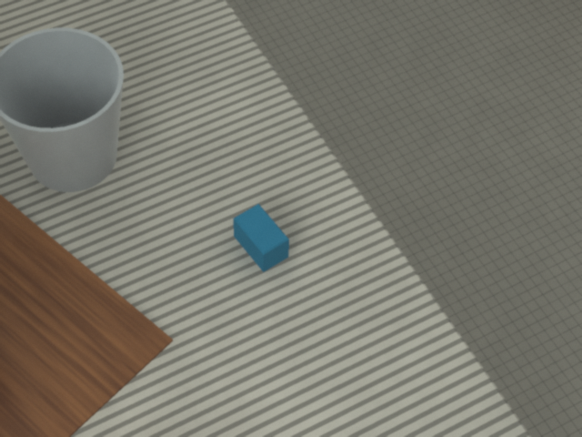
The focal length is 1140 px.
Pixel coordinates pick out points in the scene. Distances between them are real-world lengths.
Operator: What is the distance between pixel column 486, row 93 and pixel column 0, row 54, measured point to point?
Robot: The 3D distance between pixel column 486, row 93 and pixel column 0, row 54 comes to 136.8 cm.
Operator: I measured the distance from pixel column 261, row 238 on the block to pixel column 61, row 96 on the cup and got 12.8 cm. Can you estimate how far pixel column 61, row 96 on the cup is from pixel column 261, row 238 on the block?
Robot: The 3D distance between pixel column 261, row 238 on the block and pixel column 61, row 96 on the cup comes to 12.8 cm.
